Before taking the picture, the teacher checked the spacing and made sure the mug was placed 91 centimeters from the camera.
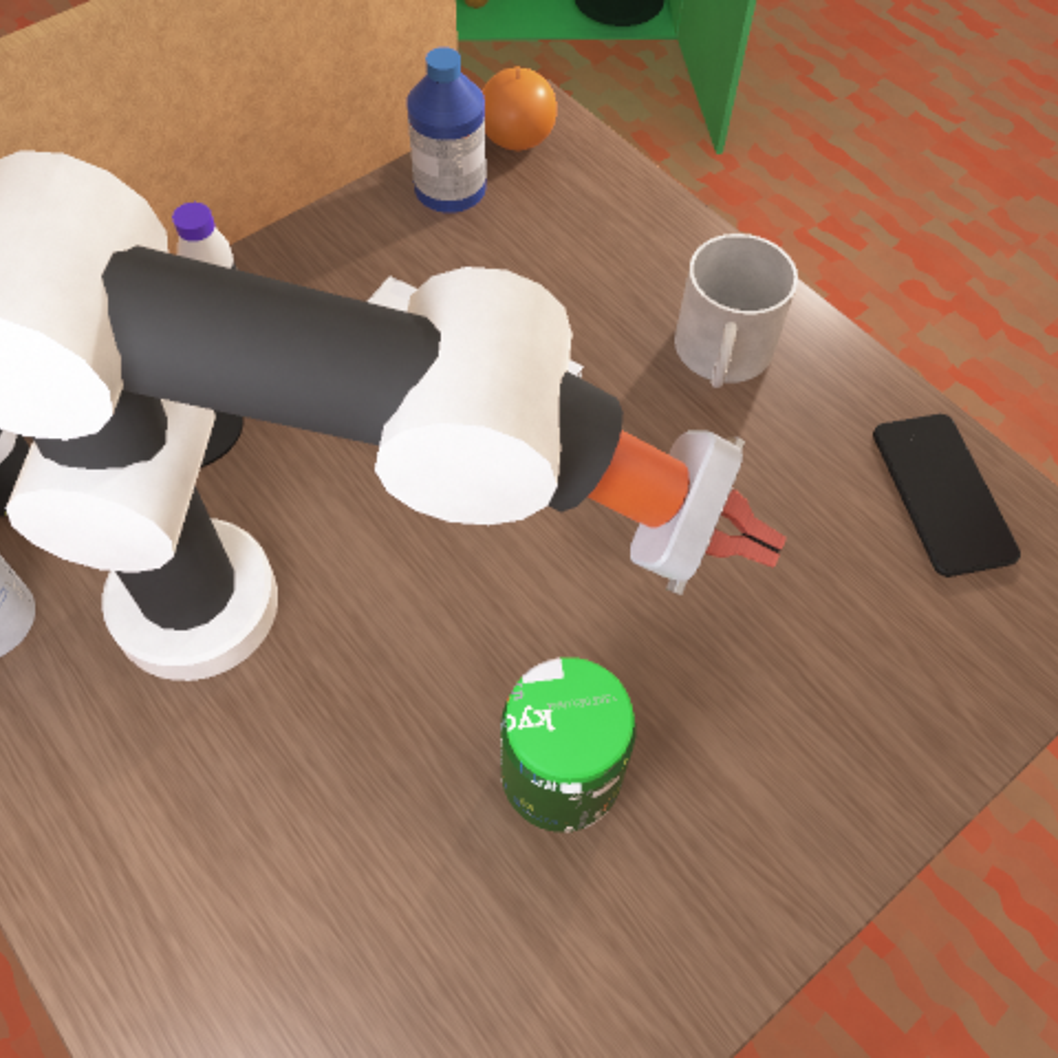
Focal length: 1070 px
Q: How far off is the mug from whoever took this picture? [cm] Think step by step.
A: Depth = 91.0 cm (given)
There's nothing to calculate: the depth is 91.0 cm.
